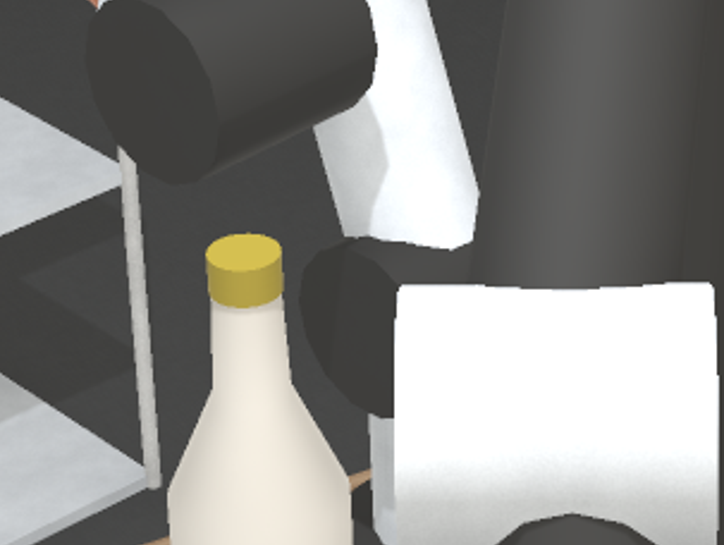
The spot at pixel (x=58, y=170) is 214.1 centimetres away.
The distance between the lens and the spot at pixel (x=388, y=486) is 120.2 centimetres.
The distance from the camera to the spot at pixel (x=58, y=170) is 214.1 centimetres.
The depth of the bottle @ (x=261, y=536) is 101.9 centimetres.
